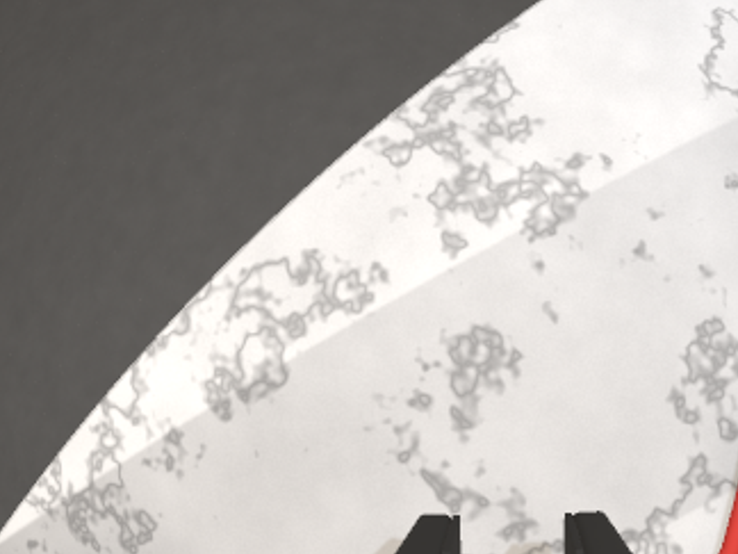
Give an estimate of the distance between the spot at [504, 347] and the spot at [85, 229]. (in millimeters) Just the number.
1233
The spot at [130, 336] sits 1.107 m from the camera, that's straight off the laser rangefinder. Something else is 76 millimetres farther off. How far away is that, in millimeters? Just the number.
1183
